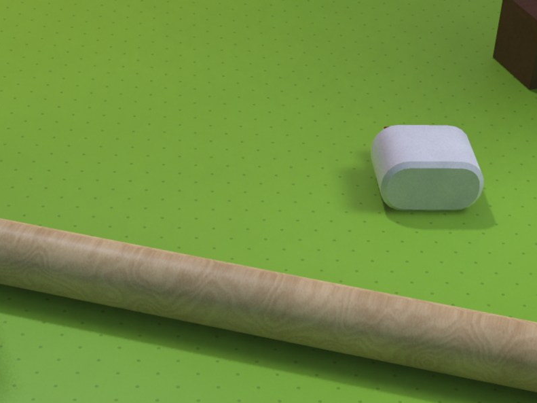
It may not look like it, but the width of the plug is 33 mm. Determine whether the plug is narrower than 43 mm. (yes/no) Yes
